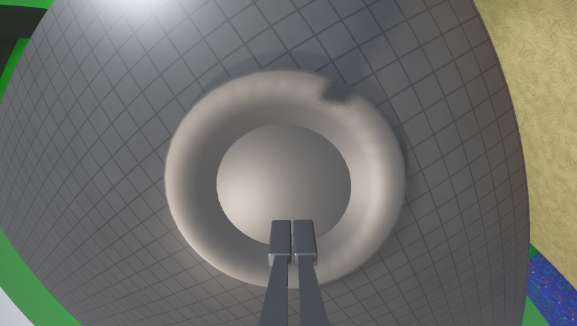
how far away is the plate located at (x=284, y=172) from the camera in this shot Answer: ~9 inches
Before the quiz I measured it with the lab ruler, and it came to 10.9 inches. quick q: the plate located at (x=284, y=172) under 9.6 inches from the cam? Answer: nope
